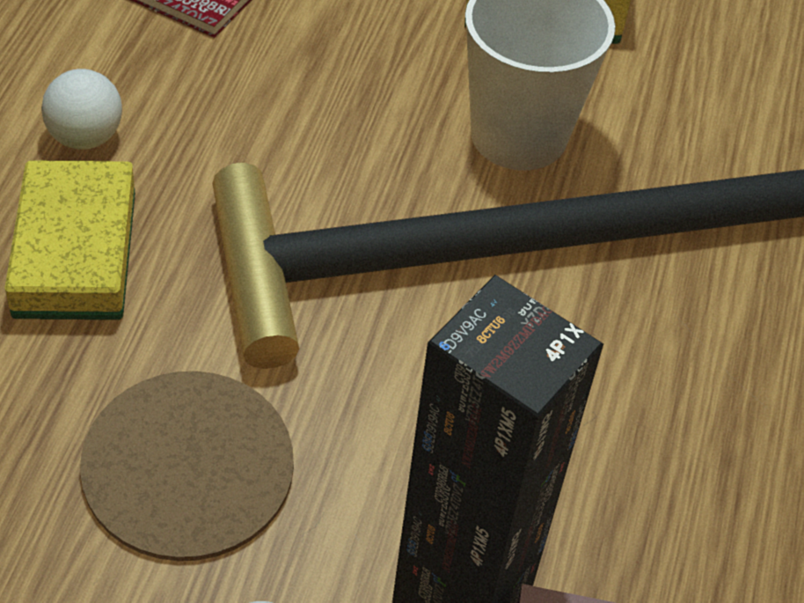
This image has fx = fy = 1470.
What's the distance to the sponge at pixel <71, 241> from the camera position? about 72.5 cm
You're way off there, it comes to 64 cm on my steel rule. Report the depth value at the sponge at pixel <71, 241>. 64 cm
